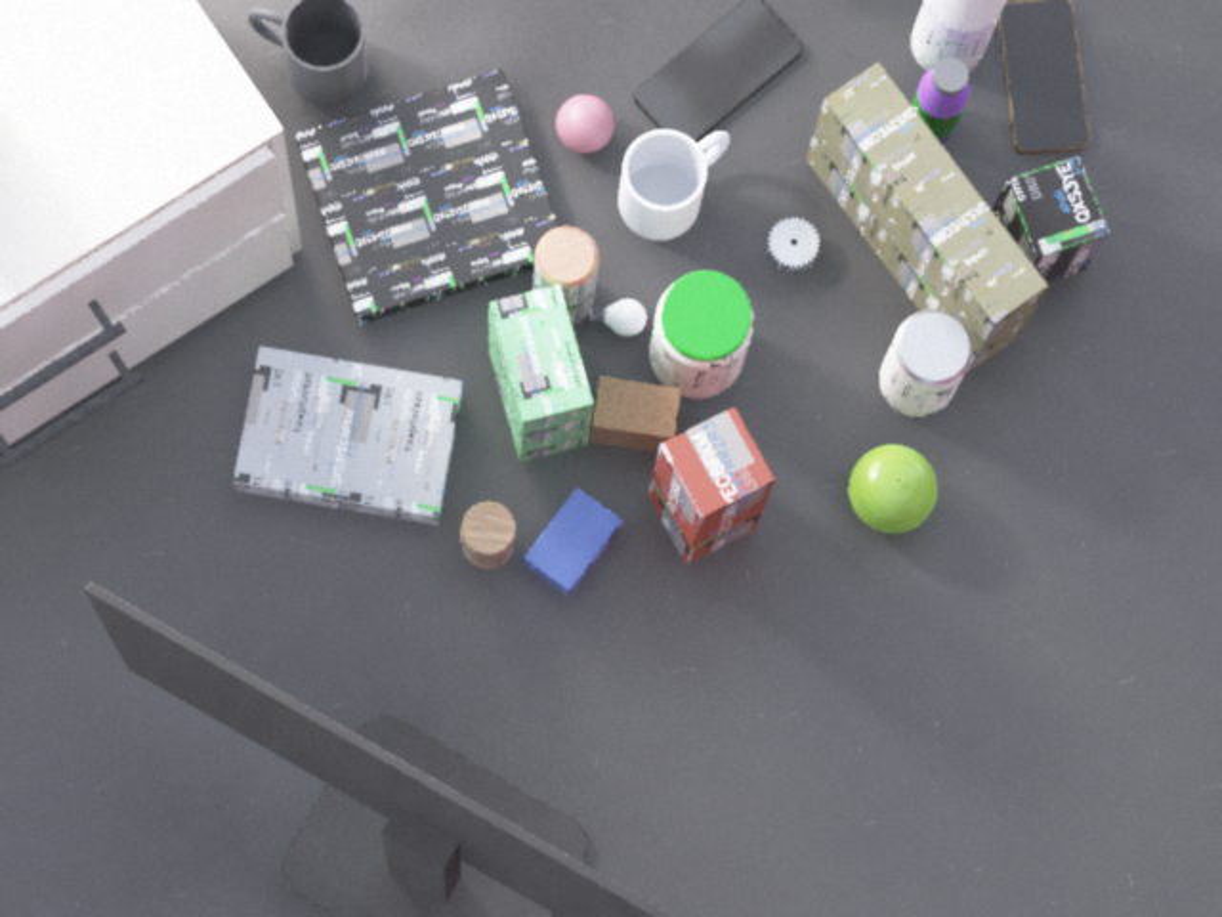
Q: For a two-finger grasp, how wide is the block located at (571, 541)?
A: 0.05 metres
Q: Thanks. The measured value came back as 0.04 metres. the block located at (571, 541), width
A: 0.04 metres
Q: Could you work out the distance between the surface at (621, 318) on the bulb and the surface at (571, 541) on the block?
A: 0.17 metres
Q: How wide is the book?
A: 0.15 metres
